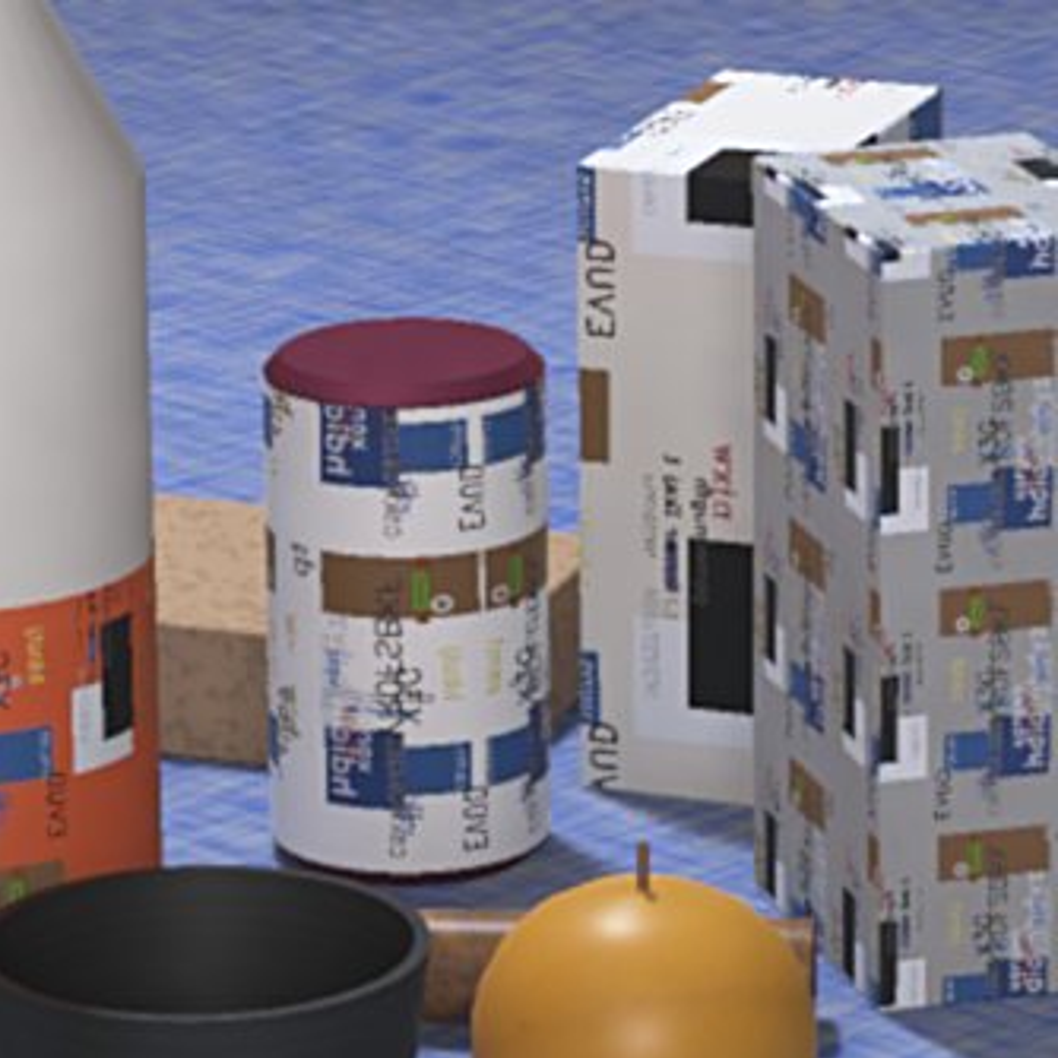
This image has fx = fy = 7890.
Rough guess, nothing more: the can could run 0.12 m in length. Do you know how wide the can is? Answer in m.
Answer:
0.06 m
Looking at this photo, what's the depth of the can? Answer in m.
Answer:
1.82 m
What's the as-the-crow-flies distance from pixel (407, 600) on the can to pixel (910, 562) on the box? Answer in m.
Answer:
0.14 m
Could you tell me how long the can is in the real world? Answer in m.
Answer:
0.13 m
